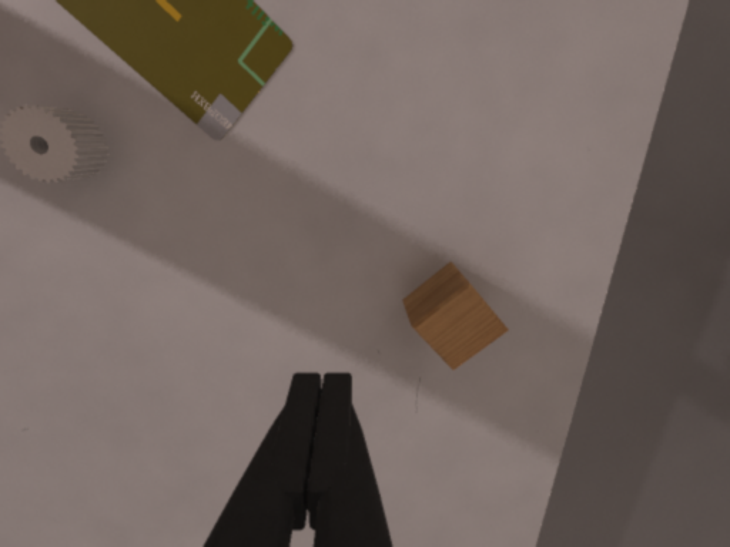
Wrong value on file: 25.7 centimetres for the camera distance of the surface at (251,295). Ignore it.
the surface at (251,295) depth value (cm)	19.2
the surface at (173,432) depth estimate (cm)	21.9
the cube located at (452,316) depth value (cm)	16.5
